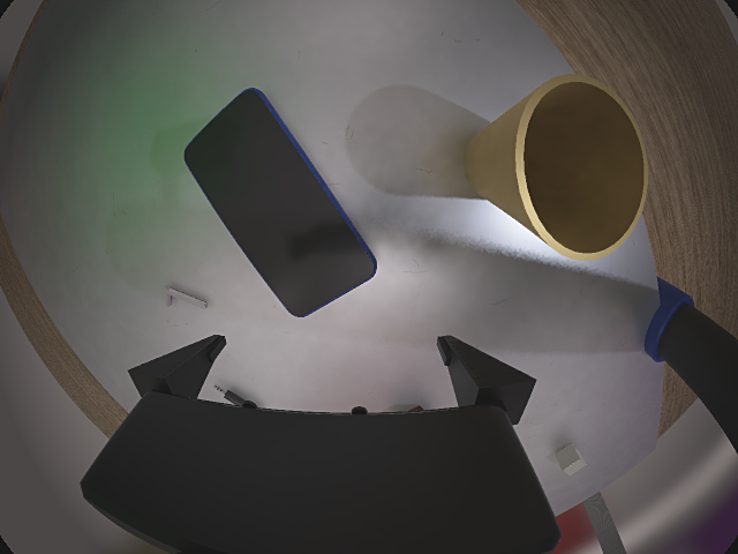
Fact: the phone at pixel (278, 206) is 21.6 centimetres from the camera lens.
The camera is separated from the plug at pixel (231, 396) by 30.4 centimetres.
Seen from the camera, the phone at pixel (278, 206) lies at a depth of 21.6 centimetres.
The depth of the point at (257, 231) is 22.4 centimetres.
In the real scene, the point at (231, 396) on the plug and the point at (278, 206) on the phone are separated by 24.8 centimetres, point to point.
